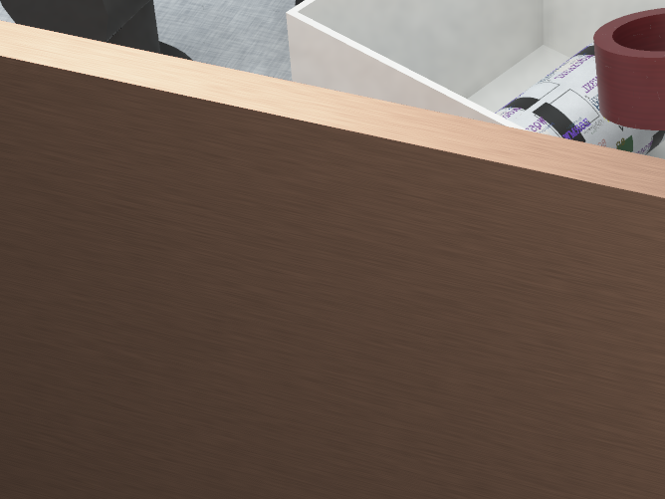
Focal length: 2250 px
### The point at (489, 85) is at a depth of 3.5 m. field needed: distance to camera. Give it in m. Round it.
3.5 m

